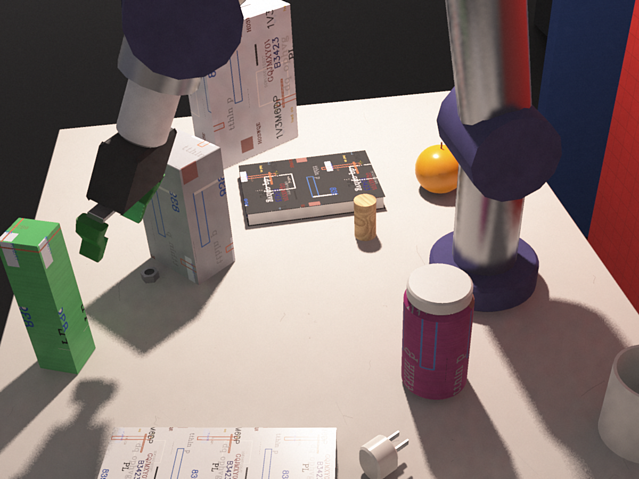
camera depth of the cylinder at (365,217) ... 39.4 inches
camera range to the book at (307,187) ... 43.1 inches
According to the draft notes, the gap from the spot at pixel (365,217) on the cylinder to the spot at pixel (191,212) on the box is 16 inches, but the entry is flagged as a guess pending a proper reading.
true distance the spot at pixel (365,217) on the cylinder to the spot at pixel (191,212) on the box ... 8.9 inches
